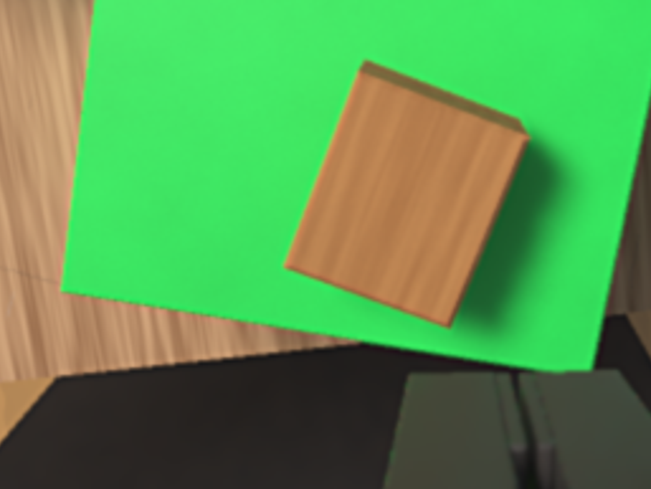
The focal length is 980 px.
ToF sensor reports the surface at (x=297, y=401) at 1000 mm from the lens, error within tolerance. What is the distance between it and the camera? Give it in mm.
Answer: 1000 mm.
